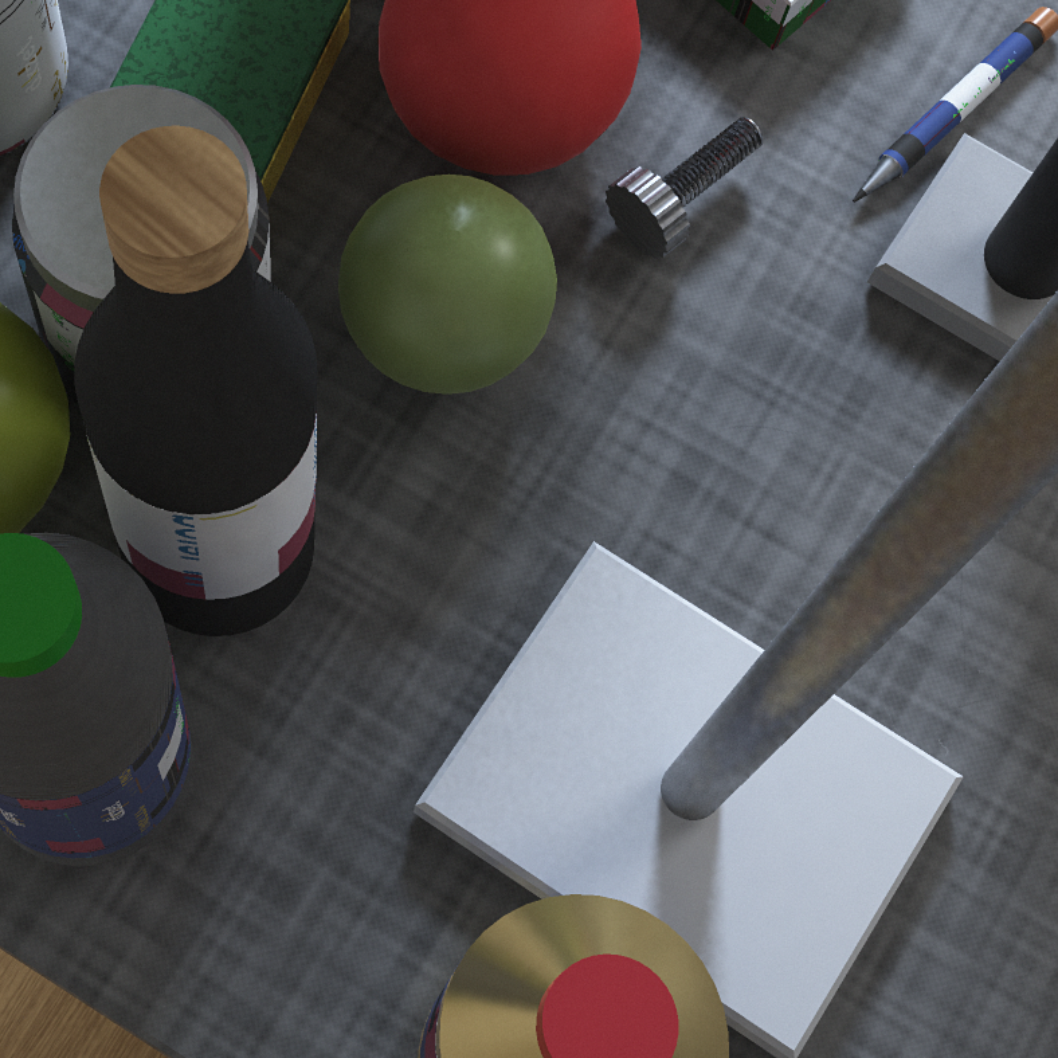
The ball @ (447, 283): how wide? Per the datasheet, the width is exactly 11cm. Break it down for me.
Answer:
Physical span = 11.0 cm (as stated)
Answer: 11.0 cm
